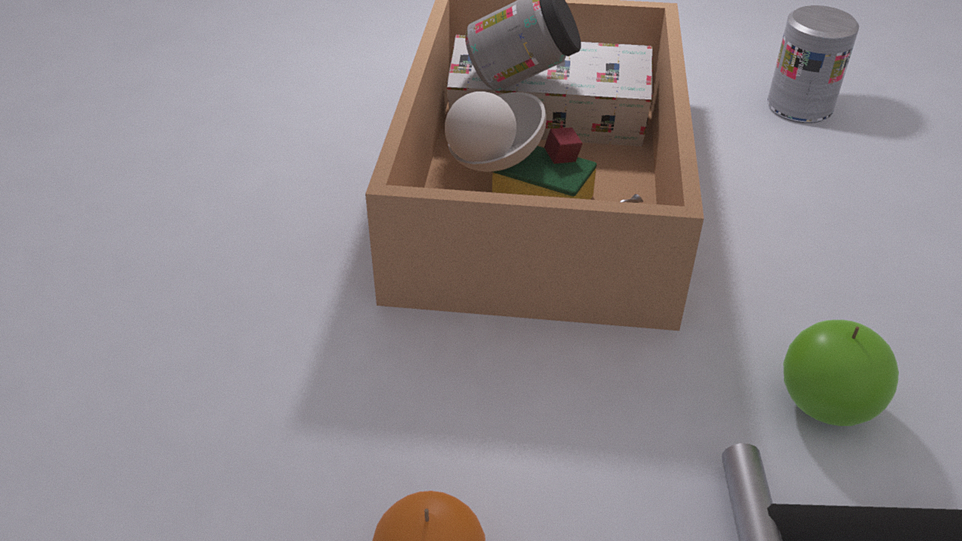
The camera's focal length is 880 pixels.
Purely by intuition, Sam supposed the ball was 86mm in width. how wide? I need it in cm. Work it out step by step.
Depth ≈ 80.1 cm
Edges: (445, 126), (515, 126)
Size in pixels = 515 - 445 = 70 px
Physical size = depth · size in pixels / focal length = 80.1 · 70 / 880 = 6.4 cm
